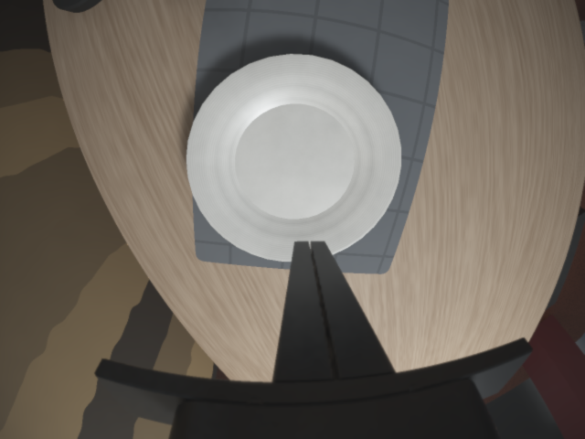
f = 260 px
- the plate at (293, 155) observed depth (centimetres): 23
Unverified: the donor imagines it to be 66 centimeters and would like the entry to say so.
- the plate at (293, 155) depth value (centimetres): 23
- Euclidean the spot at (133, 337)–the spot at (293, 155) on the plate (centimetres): 62
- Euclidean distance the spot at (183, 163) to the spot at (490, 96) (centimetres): 33
